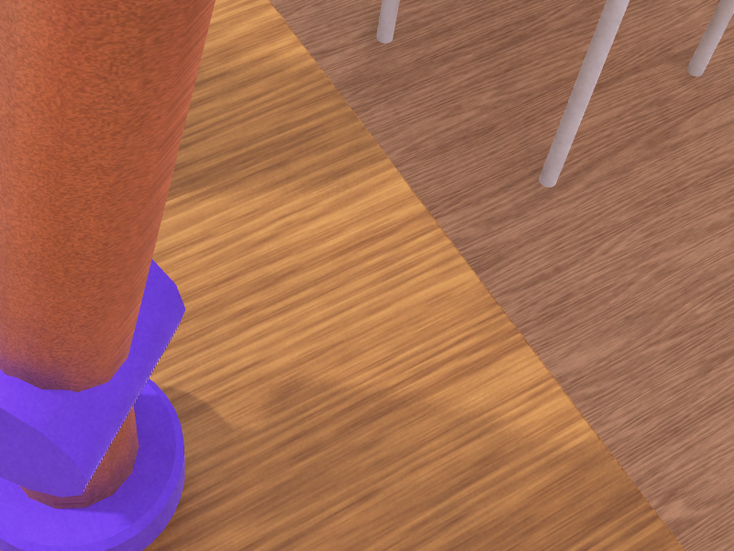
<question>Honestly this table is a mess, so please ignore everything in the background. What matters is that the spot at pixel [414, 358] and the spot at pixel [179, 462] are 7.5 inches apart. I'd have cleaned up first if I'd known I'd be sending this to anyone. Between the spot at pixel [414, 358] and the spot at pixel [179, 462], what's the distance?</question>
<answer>7.5 inches</answer>
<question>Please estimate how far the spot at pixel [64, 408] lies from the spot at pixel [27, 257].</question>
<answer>5.3 inches</answer>
